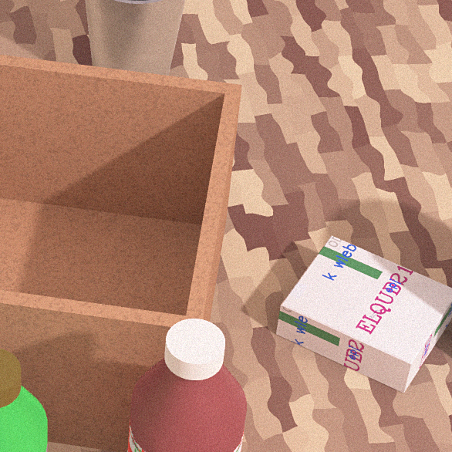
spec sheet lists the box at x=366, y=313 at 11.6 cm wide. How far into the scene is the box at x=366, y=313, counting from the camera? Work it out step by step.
Actual size ≈ 11.6 cm (your figure)
Edge pixels: (299, 281), (434, 343)
Size in the image = sqrt((434 - 299)^2 + (343 - 281)^2) = 149 px
Focal length ≈ 1830 px
Distance = focal length * actual size / size in the image = 1830 * 11.6 / 149 = 142.5 cm
